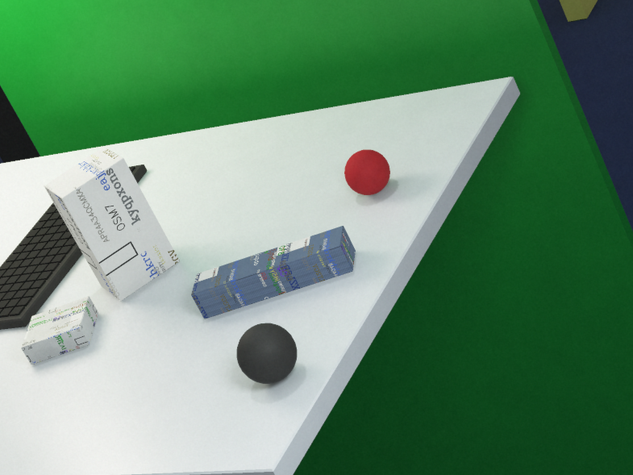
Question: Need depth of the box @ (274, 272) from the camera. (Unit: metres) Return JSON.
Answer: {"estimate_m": 2.25}

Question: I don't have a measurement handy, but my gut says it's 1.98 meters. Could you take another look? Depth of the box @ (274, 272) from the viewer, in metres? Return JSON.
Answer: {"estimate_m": 2.25}

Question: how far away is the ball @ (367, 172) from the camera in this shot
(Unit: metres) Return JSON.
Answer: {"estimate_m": 2.34}

